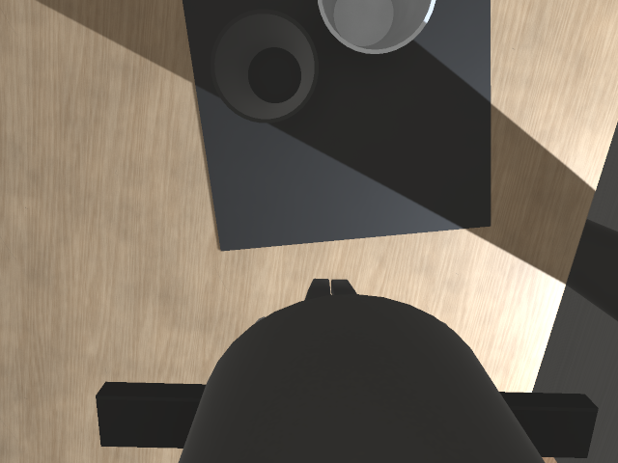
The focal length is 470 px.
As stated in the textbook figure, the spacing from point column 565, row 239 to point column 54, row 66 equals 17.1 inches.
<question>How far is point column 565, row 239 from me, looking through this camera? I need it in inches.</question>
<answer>The camera is 15.7 inches from point column 565, row 239.</answer>
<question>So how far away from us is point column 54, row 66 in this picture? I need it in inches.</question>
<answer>The camera is 14.4 inches from point column 54, row 66.</answer>
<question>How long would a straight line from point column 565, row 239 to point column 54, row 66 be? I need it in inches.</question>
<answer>The stated value is 17.1 inches.</answer>
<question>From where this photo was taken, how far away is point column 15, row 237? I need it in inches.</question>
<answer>The depth is 15.8 inches.</answer>
